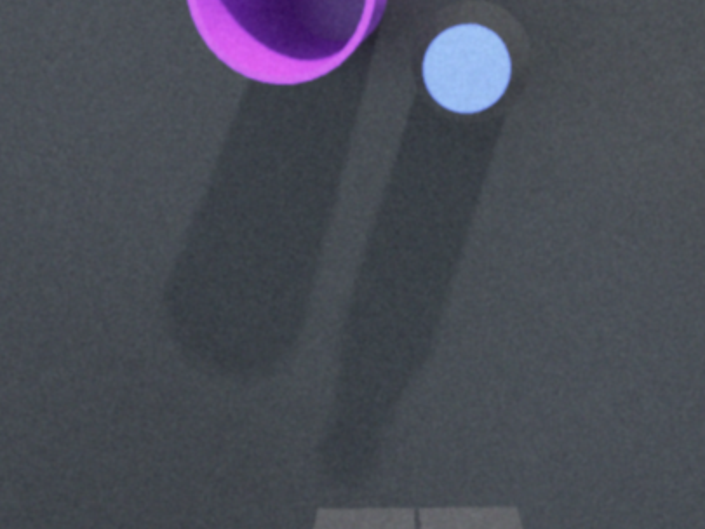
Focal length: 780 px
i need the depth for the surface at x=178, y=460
Around 51.3cm
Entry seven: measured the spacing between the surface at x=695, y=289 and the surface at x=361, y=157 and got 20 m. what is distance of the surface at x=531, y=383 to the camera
Around 45.4cm
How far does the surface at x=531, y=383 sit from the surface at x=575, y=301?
Around 5.6cm
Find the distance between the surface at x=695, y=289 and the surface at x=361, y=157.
About 19.7cm, going by the photo. Is 20 m a typo?
